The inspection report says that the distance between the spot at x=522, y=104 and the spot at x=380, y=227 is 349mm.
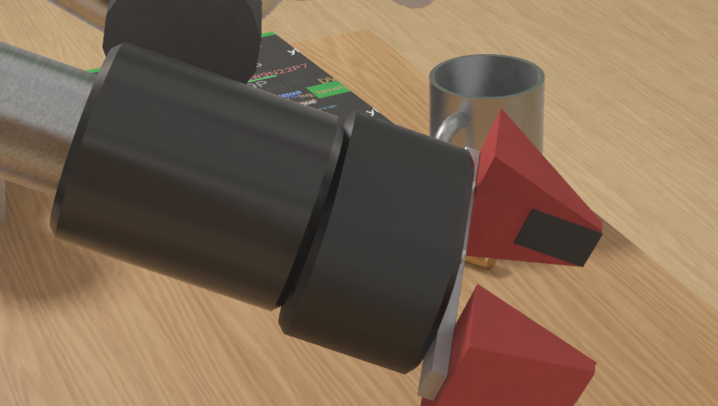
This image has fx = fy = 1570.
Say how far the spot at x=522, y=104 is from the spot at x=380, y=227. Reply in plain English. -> Straight line: 349mm.
